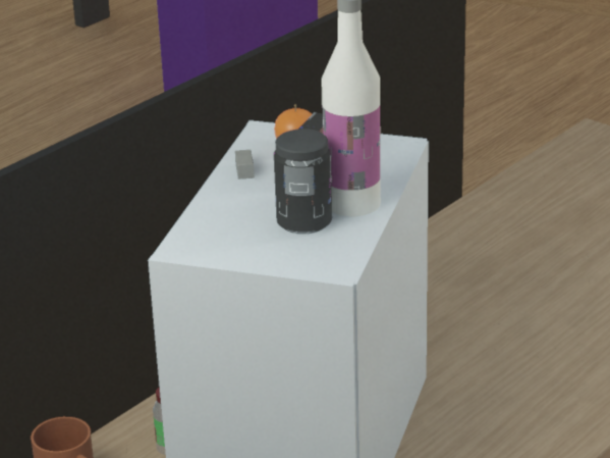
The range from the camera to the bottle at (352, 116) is 2.14 meters.
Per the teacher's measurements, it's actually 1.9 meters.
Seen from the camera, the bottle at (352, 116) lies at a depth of 1.9 meters.
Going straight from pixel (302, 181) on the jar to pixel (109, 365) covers 0.87 meters.
